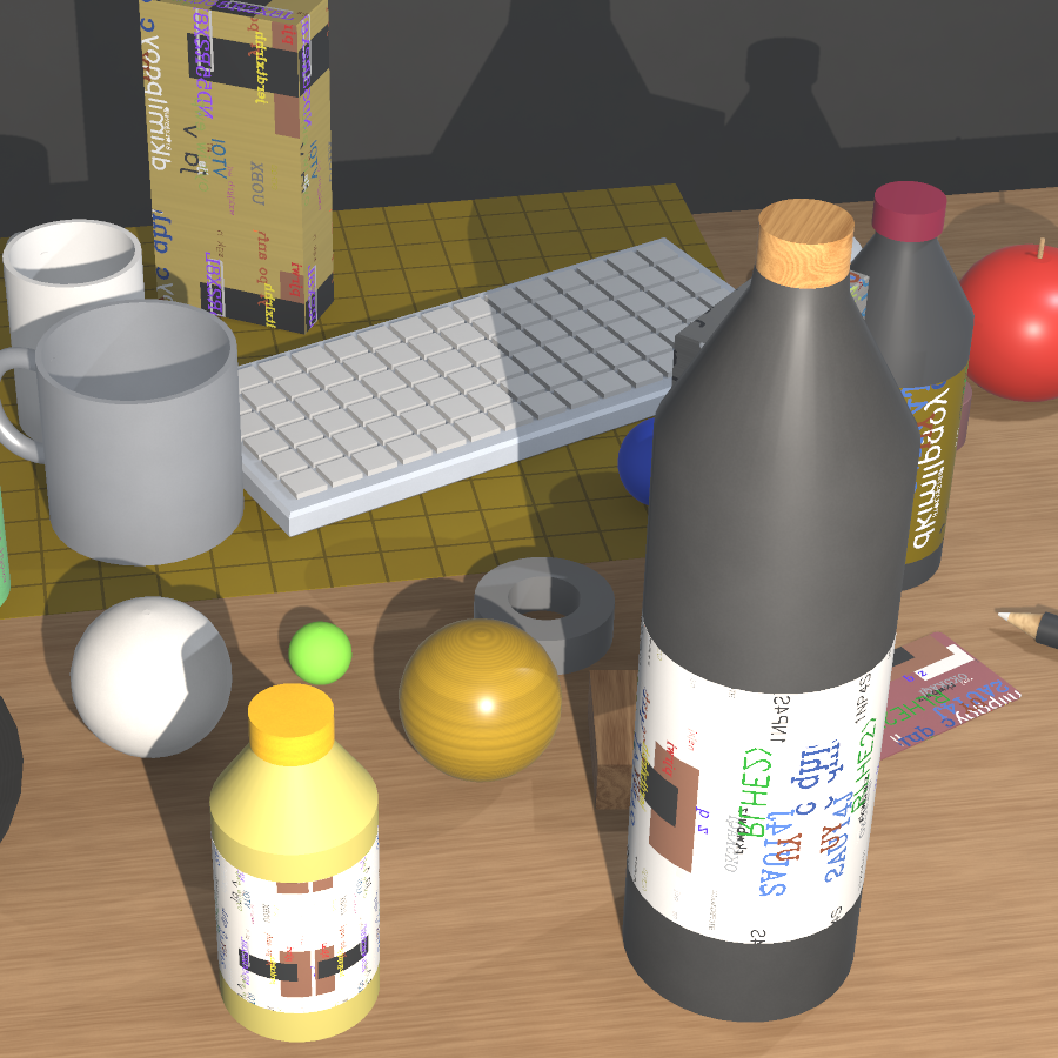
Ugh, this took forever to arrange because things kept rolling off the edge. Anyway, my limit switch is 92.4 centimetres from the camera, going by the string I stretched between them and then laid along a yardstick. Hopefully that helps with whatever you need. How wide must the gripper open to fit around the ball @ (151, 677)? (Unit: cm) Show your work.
Depth ≈ 109.3 cm
Endpoints: (94, 733), (208, 619)
Size in the image = √((208 - 94)² + (733 - 619)²) = 161 px
Focal length ≈ 2680 px
Real size = depth × size in the image / focal length = 109.3 × 161 / 2680 = 6.6 cm
